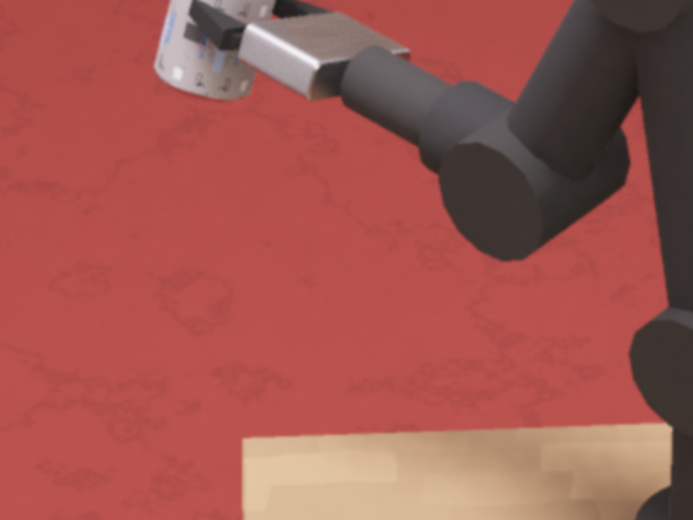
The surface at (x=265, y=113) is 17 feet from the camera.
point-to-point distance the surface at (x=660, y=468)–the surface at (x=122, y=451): 5 feet
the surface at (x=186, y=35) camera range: 11 feet
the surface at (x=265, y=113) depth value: 17 feet
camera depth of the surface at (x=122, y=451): 15 feet
